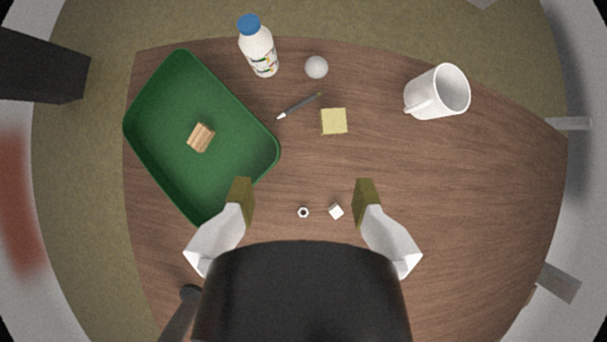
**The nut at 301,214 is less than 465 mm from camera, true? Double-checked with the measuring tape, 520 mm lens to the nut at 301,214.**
nope

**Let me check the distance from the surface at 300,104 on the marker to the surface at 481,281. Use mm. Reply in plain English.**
1029 mm

